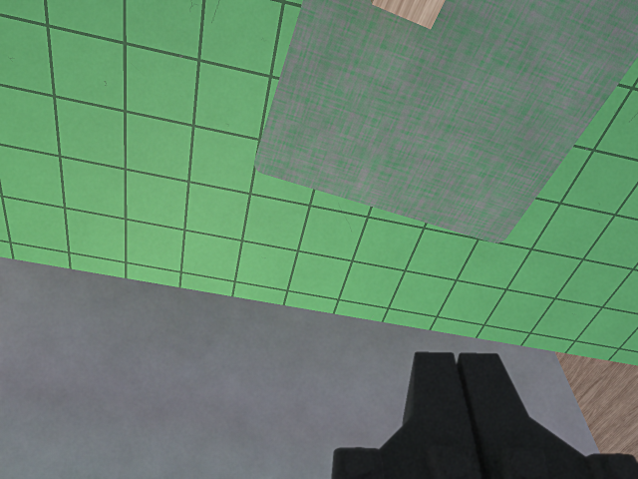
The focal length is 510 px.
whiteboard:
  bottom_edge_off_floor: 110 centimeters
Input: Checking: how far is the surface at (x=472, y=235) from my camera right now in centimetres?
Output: ~44.3 centimeters.
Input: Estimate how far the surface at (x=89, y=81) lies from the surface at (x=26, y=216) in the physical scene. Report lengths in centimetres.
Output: ~14.7 centimeters.
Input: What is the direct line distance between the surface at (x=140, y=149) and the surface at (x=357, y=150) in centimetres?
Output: ~16.9 centimeters.
